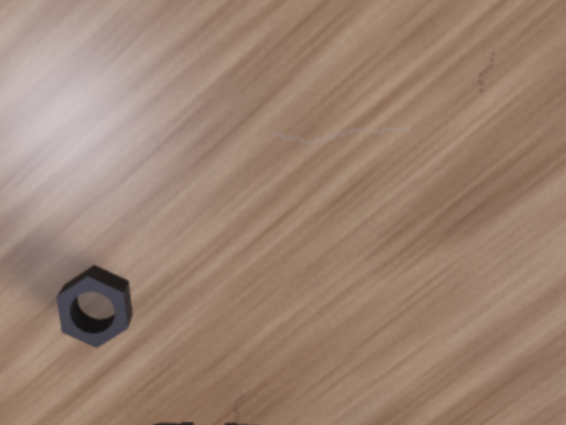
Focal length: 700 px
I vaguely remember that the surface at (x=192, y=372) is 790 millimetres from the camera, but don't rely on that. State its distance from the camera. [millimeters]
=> 142 millimetres
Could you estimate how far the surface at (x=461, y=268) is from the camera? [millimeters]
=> 139 millimetres
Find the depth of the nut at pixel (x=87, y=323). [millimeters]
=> 134 millimetres
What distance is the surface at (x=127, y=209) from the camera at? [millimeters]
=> 132 millimetres
